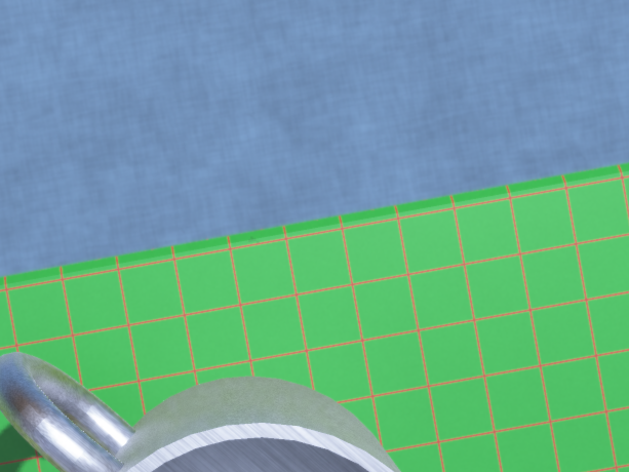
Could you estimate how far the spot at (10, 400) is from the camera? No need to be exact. ~41 centimetres
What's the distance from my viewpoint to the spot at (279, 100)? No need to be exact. ~142 centimetres
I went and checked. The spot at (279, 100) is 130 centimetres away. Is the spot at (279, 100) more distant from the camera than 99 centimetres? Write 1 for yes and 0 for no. 1
